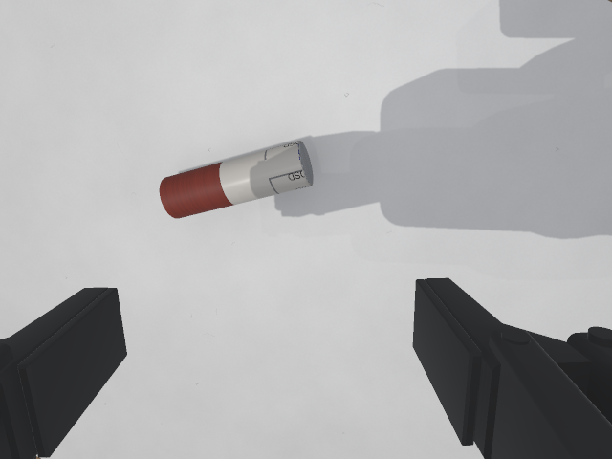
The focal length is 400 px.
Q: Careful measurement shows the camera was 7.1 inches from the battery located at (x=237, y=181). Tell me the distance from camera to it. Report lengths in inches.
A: 7.1
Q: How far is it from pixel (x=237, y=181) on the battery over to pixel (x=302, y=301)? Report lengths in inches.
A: 3
